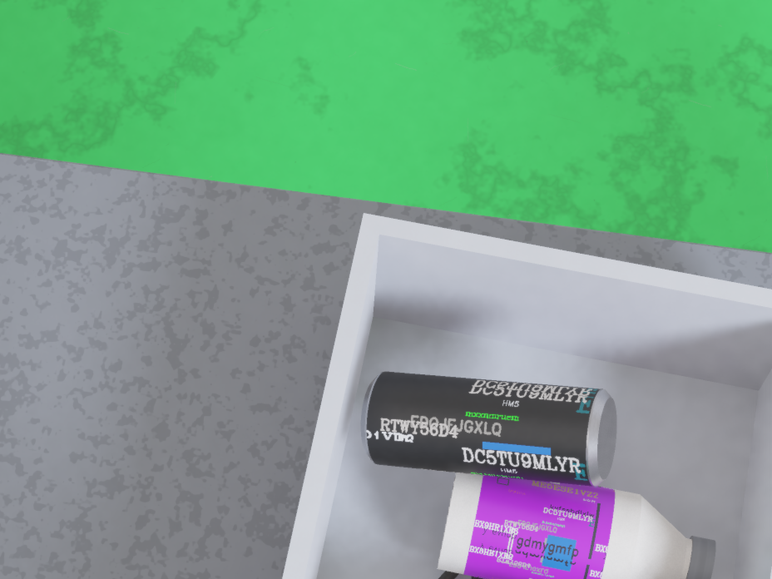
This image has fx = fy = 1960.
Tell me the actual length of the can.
roughly 139 mm
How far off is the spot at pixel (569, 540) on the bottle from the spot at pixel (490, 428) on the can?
roughly 81 mm
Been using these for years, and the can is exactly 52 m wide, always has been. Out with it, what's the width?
I think there's been a mix-up: it looks like 52 mm, not 52 m.
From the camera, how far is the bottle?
roughly 1081 mm
